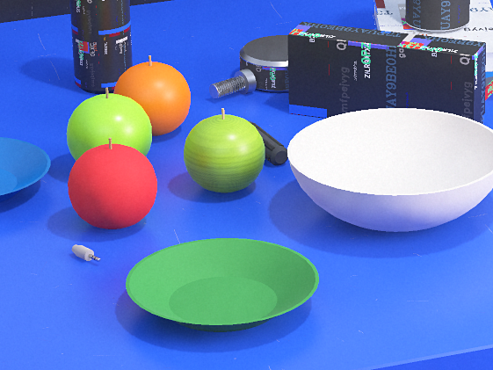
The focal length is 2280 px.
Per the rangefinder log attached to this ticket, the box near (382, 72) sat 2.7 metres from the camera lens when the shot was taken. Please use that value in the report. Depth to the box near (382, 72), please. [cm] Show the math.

Depth = 270.0 cm, as given
There's nothing to calculate: the depth is 270.0 cm.
